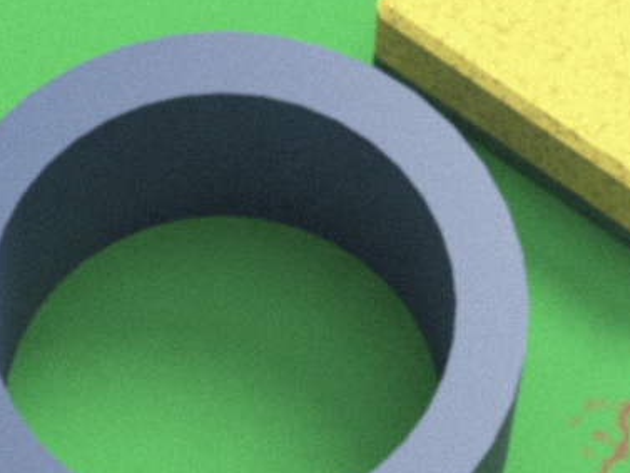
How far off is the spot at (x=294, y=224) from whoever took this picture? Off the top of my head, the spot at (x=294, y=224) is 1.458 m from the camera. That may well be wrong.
0.669 m
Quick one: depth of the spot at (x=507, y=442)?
0.629 m
